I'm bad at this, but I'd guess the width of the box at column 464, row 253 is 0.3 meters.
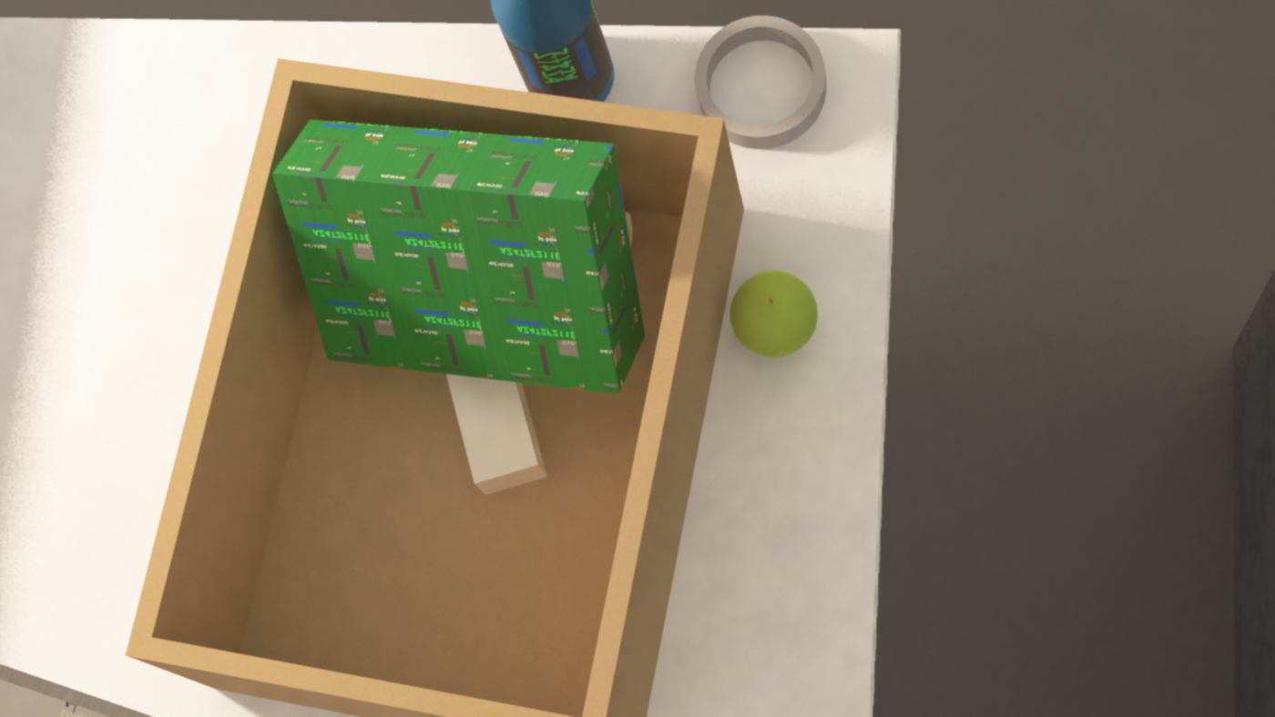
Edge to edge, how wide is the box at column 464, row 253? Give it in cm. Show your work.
Distance ≈ 136.2 cm
Edge pixels: (293, 243), (634, 270)
Size in the image = √((634 − 293)² + (270 − 243)²) = 342 px
Focal length ≈ 2100 px
Physical size = distance × size in the image ÷ focal length = 136.2 × 342 ÷ 2100 = 22.2 cm
